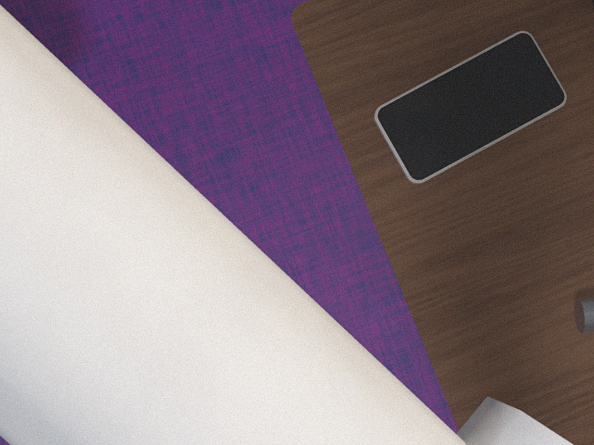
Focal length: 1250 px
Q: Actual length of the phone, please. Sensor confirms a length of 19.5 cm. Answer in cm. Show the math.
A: Actual size = 19.5 cm (your figure)
Answer: 19.5 cm
